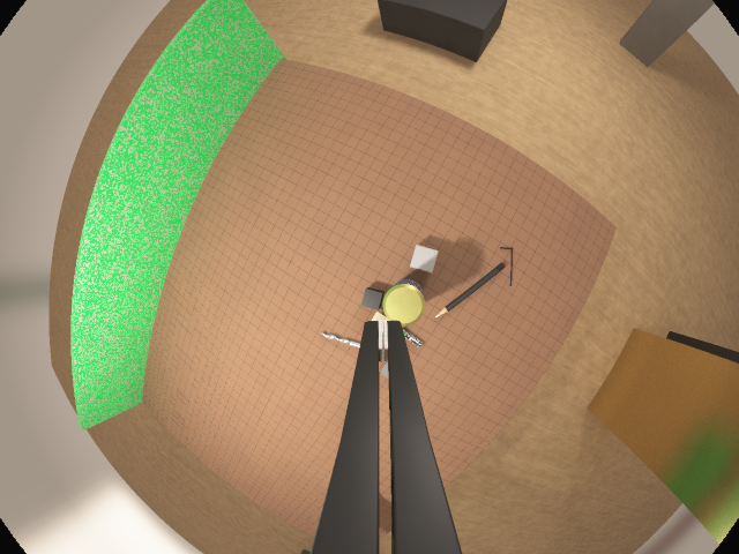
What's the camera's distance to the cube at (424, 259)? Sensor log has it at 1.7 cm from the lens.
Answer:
About 42.2 cm, going by the photo. Is 1.7 cm a typo?
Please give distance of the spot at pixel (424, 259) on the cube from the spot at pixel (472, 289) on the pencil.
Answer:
10.1 cm
